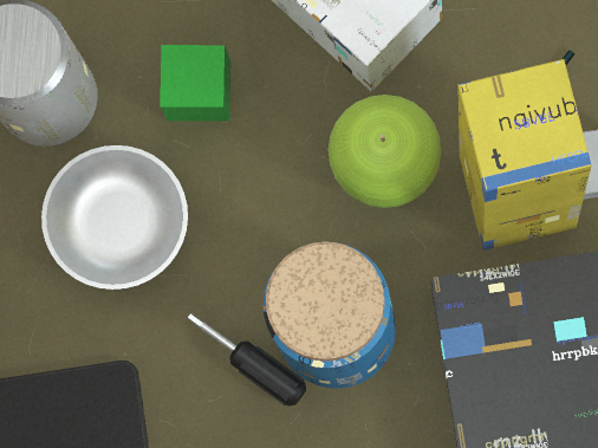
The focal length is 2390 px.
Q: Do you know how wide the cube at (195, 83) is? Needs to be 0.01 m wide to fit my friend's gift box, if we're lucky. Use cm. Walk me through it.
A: Distance: about 151.7 cm
Edge pixels: (161, 83), (229, 83)
Size in the image = 229 - 161 = 68 px
Real size = distance * size in the image / focal length = 151.7 * 68 / 2390 = 4.3 cm
